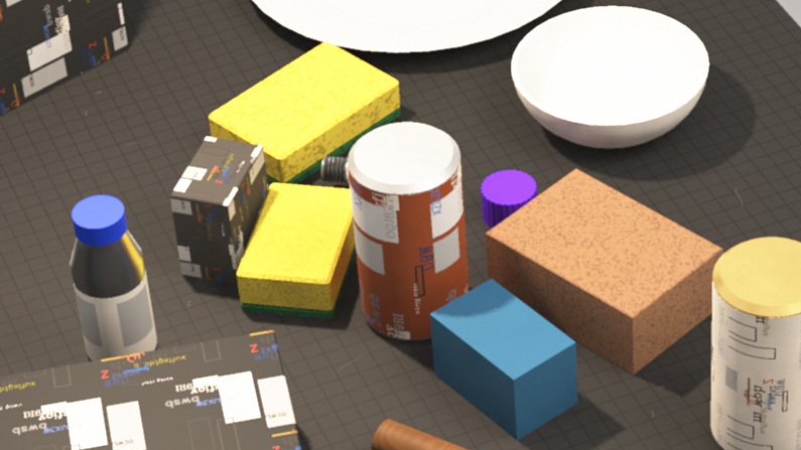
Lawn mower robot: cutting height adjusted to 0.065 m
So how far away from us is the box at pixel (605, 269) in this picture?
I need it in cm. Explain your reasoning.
True size ≈ 13.0 cm
Endpoints: (513, 214), (698, 323)
Size in the image = √((698 - 513)² + (323 - 214)²) = 215 px
Focal length ≈ 2790 px
Distance = focal length × true size / size in the image = 2790 × 13.0 / 215 = 168.7 cm
